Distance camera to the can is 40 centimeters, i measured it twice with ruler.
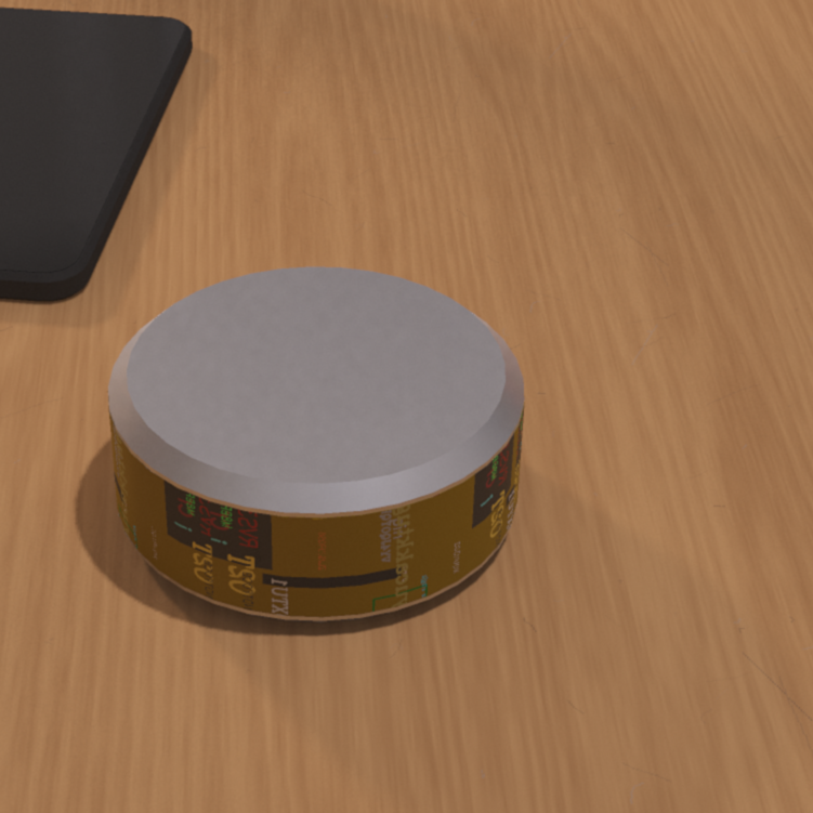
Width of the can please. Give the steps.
Depth ~ 40.0 cm, as given
Endpoints: (112, 444), (521, 444)
Span in the image = 521 - 112 = 409 px
Focal length ~ 1990 px
Actual span = depth * span in the image / focal length = 40.0 * 409 / 1990 = 8.2 cm
